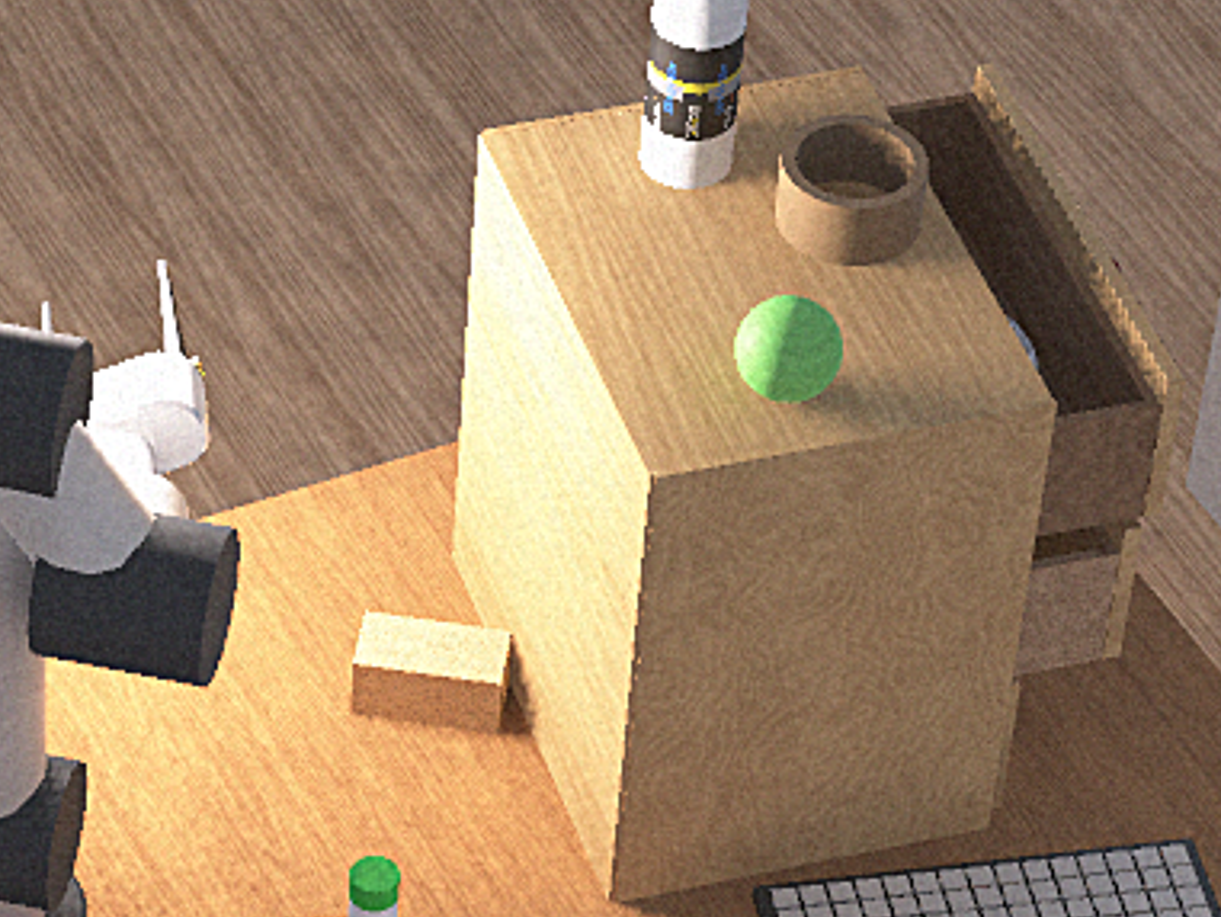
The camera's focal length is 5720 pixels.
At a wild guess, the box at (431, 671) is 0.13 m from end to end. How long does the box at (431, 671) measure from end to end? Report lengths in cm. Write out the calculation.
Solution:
Distance from the camera ≈ 385.9 cm
Endpoints: (354, 661), (506, 682)
Size in the image = √((506 - 354)² + (682 - 661)²) = 153 px
True size = distance from the camera · size in the image / focal length = 385.9 · 153 / 5720 = 10.3 cm
